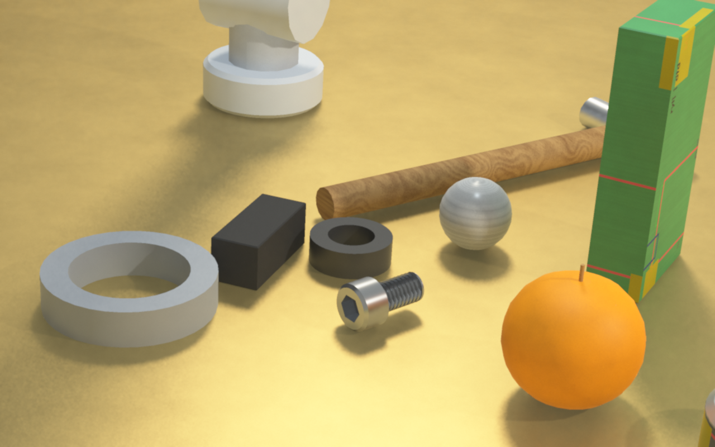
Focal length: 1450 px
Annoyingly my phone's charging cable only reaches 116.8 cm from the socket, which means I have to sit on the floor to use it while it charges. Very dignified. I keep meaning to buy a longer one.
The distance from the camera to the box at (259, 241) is 93.6 cm.
